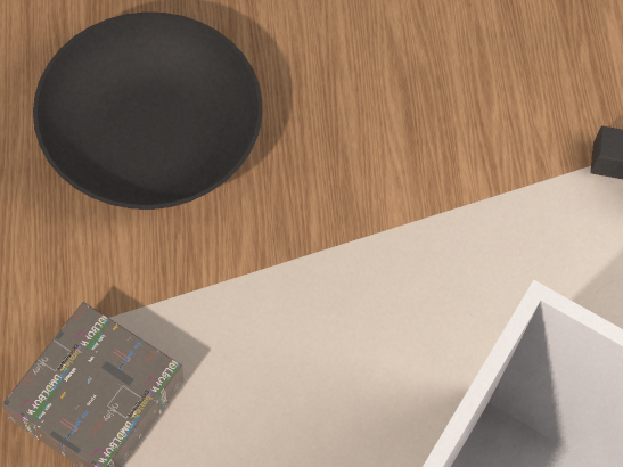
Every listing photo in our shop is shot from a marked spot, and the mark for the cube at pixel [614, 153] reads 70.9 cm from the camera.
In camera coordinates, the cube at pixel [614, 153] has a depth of 70.9 cm.
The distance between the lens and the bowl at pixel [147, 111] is 72.5 cm.
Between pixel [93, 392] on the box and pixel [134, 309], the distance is 5.8 cm.
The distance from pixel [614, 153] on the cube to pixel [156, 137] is 23.6 cm.
